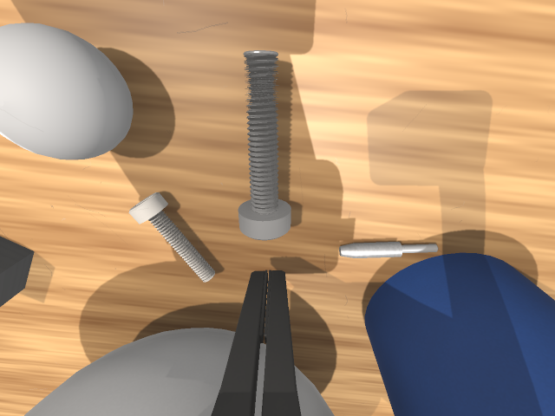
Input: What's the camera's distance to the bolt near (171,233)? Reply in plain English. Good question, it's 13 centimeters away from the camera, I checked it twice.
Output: The distance between the lens and the bolt near (171,233) is 13 centimeters.
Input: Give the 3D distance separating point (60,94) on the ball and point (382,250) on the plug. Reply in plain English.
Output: Taking depth into account, point (60,94) on the ball and point (382,250) on the plug are 14.9 centimeters apart.
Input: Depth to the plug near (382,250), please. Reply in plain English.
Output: The camera is separated from the plug near (382,250) by 13.4 centimeters.
